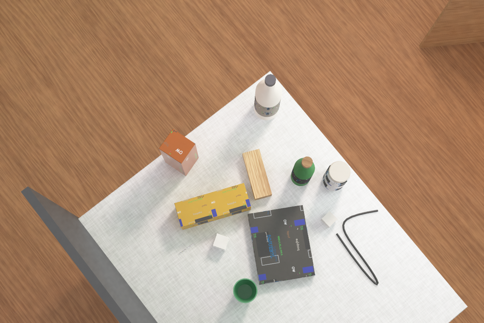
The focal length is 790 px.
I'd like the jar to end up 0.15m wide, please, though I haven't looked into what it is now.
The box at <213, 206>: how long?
0.21m

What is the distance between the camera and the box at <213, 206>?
2.29m

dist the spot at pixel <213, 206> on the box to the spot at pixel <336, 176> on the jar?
0.37m

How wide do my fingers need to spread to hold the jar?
0.06m

